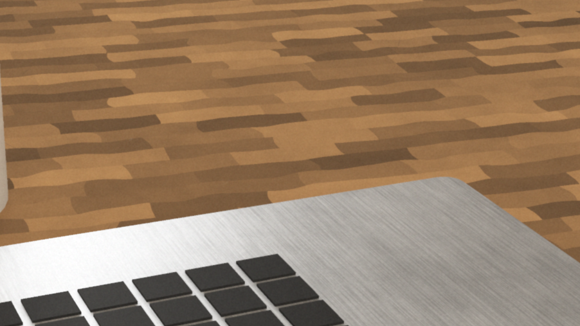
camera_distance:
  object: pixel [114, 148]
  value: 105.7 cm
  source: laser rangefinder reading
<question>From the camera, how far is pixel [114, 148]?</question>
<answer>105.7 cm</answer>
